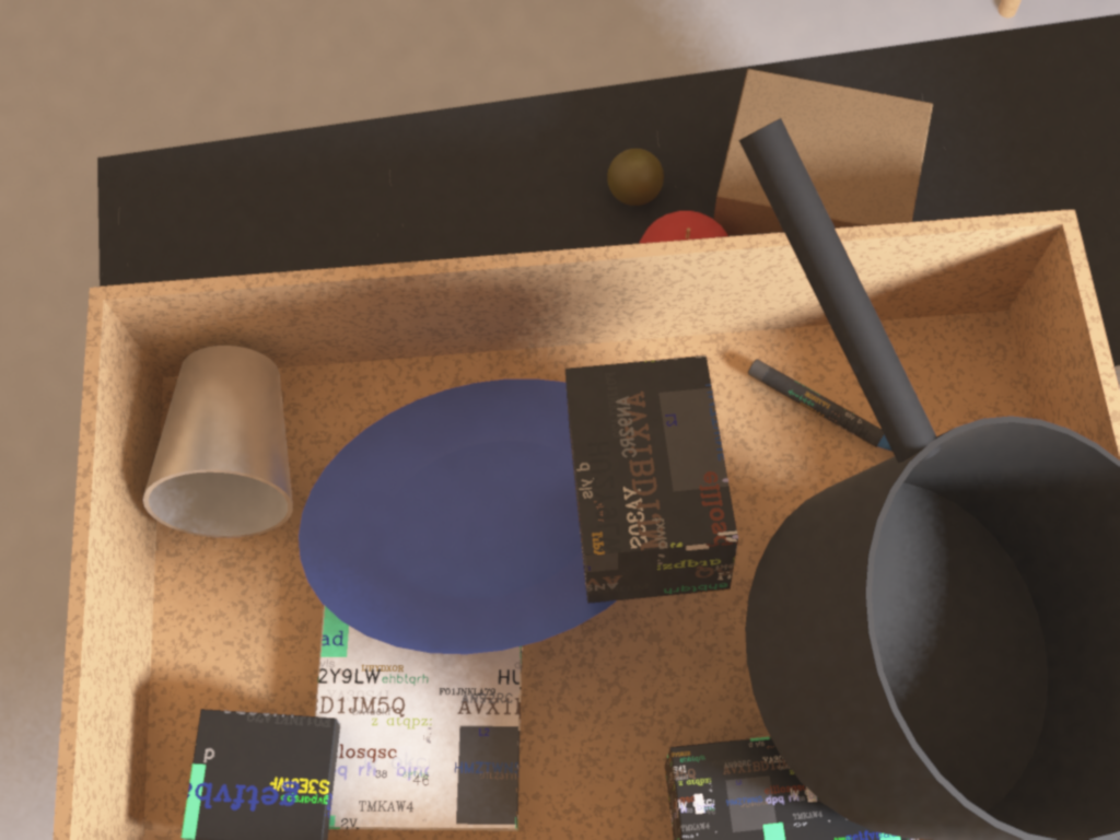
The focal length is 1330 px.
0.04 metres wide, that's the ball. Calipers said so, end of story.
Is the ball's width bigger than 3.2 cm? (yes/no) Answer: Yes
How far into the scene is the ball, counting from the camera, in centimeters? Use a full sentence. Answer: The scene depth at the ball is 95 cm.
